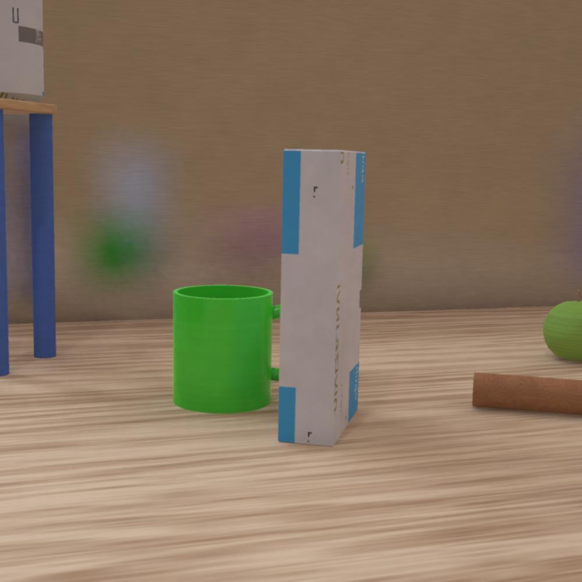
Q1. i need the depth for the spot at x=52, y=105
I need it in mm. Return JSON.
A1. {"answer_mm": 777}

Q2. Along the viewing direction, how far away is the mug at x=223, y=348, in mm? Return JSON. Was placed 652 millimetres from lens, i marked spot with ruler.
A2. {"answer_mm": 652}

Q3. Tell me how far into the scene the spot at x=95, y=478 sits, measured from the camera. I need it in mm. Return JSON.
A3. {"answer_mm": 521}

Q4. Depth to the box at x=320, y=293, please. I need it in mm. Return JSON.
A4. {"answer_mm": 574}

